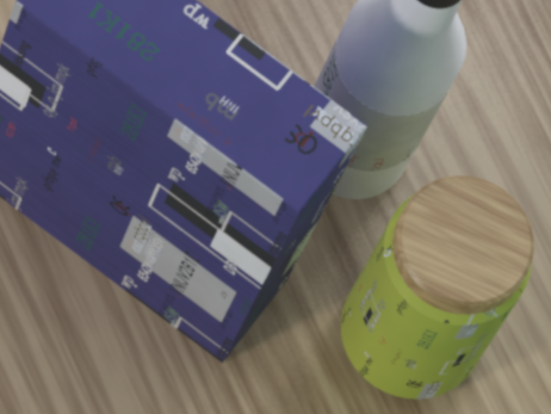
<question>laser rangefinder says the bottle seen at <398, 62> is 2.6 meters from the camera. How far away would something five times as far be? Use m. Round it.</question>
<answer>13 meters</answer>
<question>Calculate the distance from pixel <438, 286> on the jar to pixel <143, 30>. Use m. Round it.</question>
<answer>0.2 meters</answer>
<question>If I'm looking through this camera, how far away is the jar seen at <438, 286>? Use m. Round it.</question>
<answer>2.6 meters</answer>
